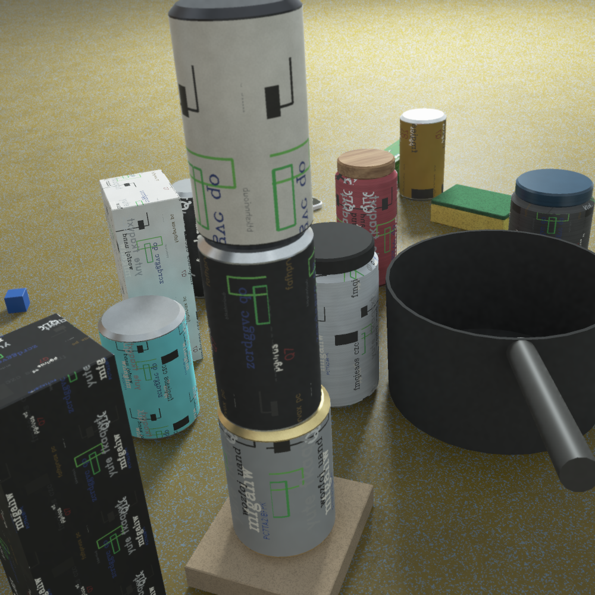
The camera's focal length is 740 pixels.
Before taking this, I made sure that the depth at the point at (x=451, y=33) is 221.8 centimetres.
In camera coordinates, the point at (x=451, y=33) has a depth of 221.8 centimetres.
